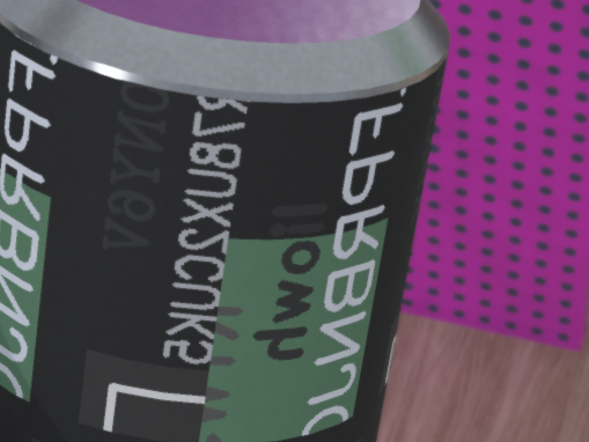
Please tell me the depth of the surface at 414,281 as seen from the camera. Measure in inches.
61.7 in

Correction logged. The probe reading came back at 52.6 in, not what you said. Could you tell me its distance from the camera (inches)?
52.6 in

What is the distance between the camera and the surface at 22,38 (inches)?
8.4 in

